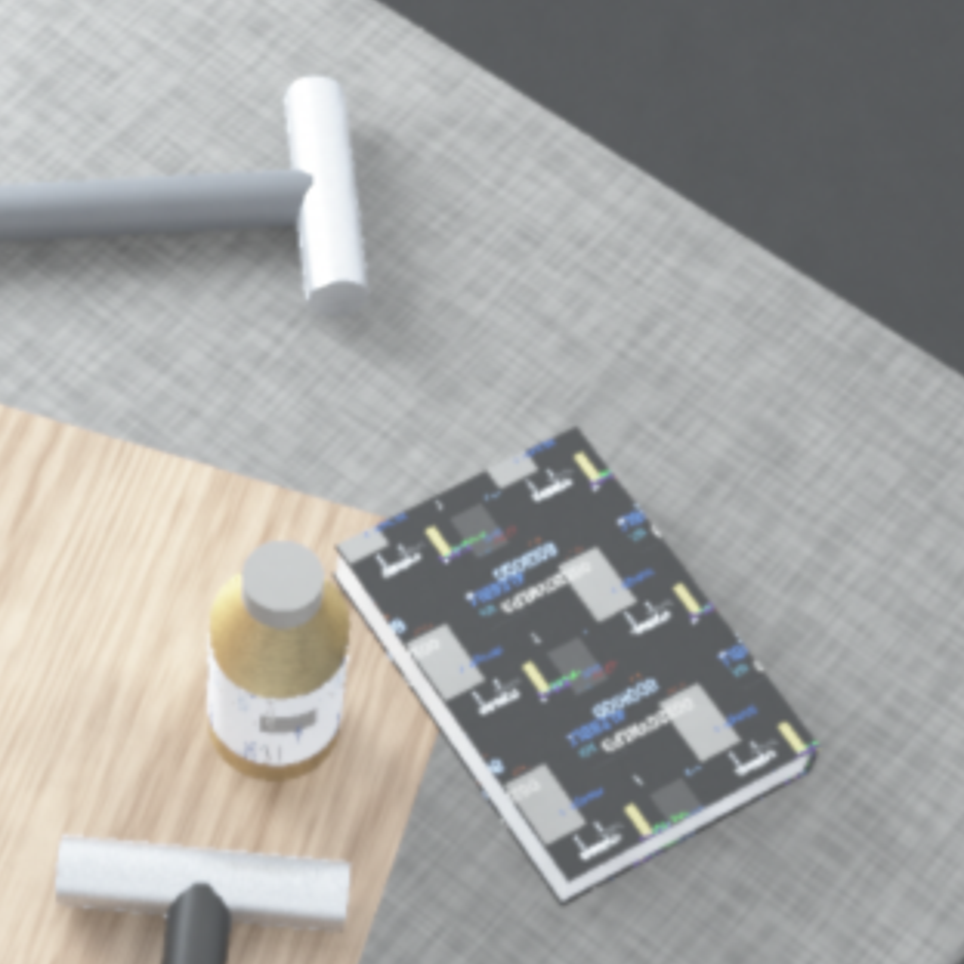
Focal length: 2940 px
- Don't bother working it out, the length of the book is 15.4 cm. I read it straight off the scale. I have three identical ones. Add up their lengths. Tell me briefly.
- That would be 46.2 cm.
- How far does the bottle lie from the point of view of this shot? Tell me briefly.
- That's 96.1 cm.
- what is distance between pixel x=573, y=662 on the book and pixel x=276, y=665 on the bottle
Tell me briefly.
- Straight line: 12.4 cm.
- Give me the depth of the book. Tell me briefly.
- The camera is 102.6 cm from the book.
